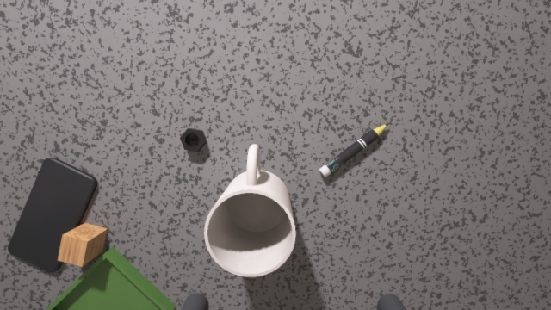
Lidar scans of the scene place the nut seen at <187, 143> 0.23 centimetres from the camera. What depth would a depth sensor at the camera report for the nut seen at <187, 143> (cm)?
That 0.23 centimetres doesn't fit this picture. I'd estimate 32.2 centimetres.
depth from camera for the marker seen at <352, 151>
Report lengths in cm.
Approximately 32 centimetres.
